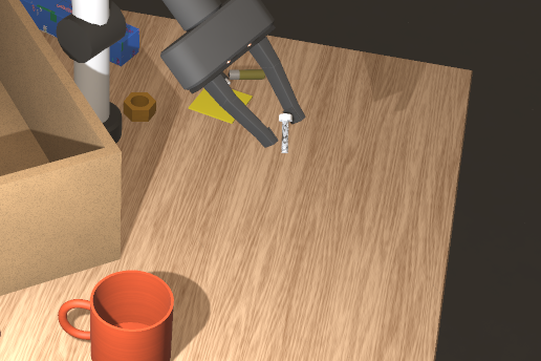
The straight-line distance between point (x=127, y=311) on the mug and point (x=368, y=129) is 0.49 m.
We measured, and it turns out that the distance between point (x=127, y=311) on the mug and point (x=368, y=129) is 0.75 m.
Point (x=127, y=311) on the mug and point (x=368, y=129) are 0.75 m apart.
